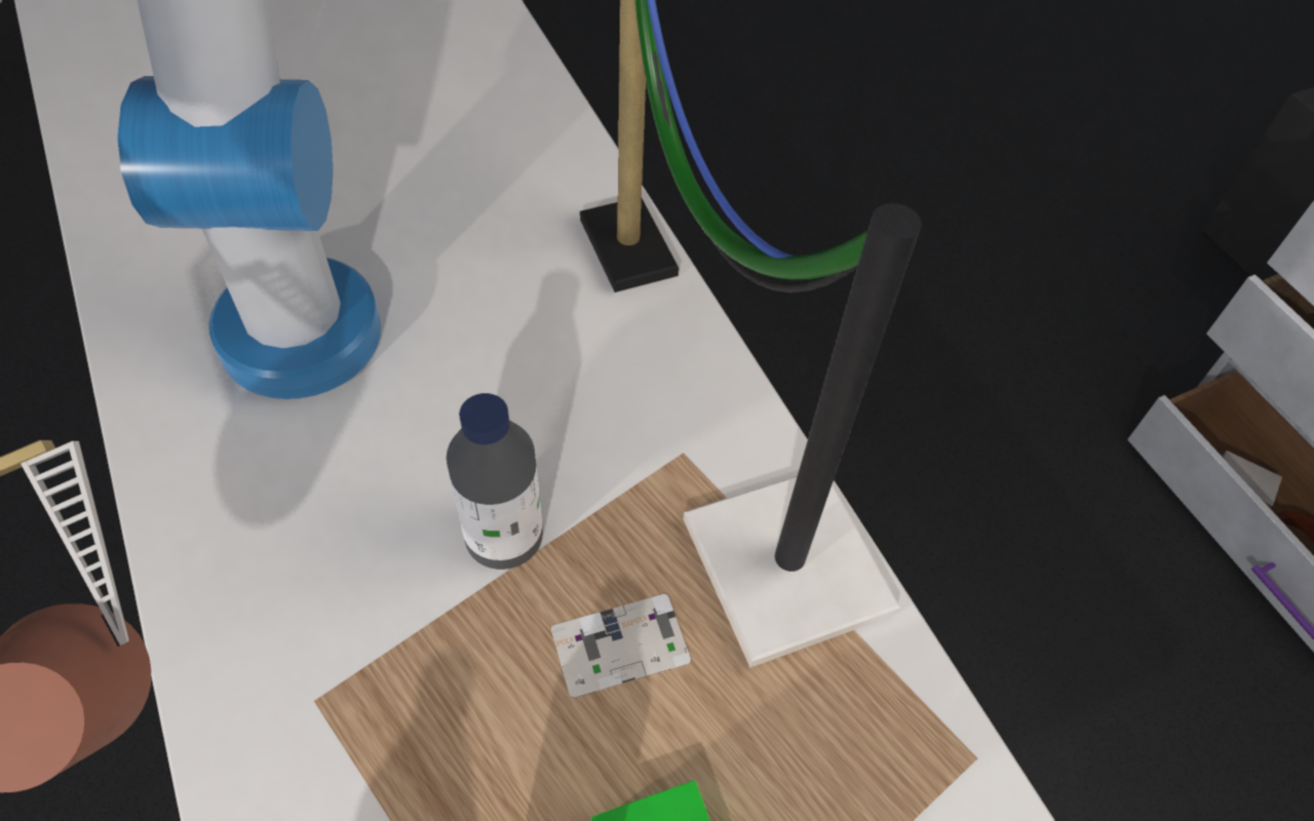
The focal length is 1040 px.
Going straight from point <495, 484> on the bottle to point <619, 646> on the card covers 15.1 cm.
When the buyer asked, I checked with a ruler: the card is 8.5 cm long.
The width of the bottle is 5.4 cm.
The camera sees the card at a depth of 71.9 cm.
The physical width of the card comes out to 5.2 cm.
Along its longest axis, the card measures 8.5 cm.
